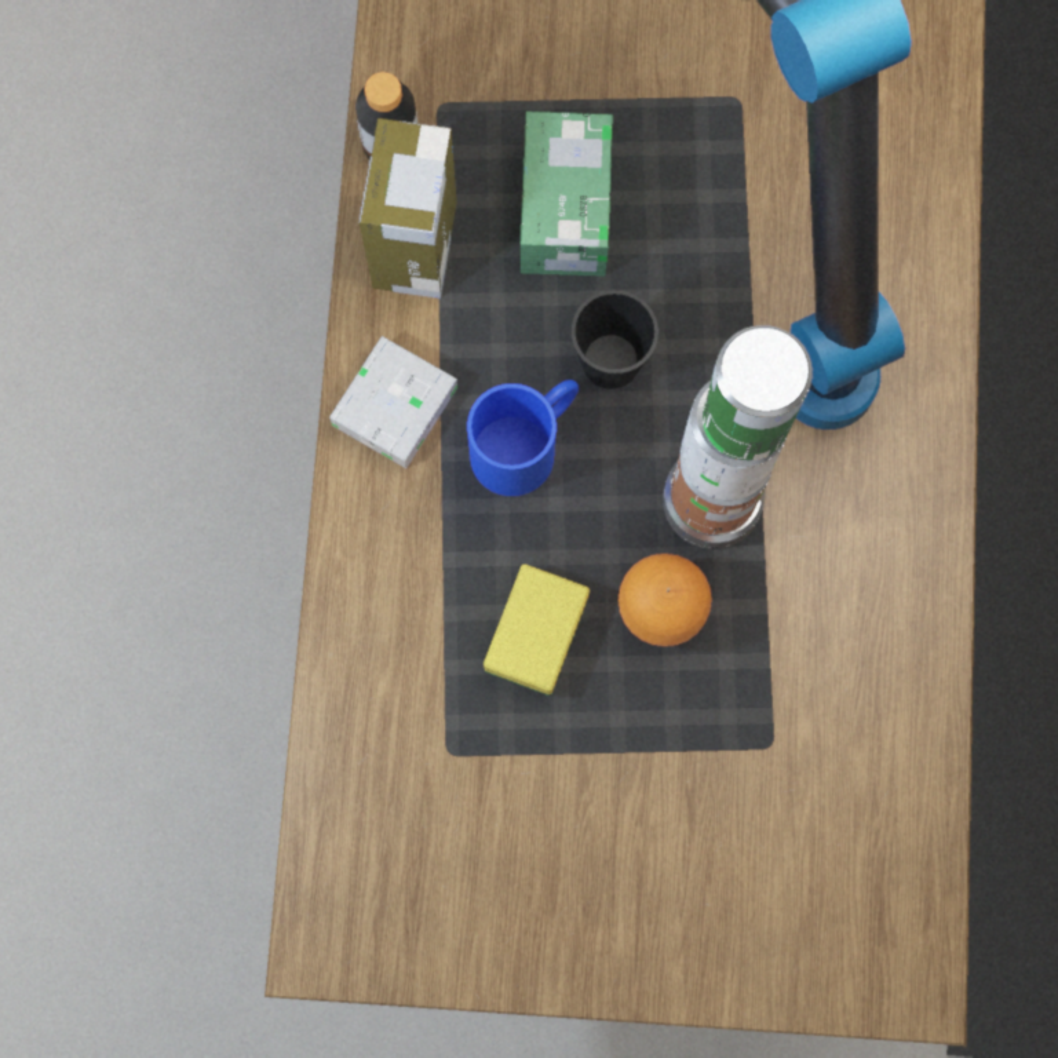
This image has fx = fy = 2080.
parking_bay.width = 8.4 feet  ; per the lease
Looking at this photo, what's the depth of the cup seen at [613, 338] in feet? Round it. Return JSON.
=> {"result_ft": 6}
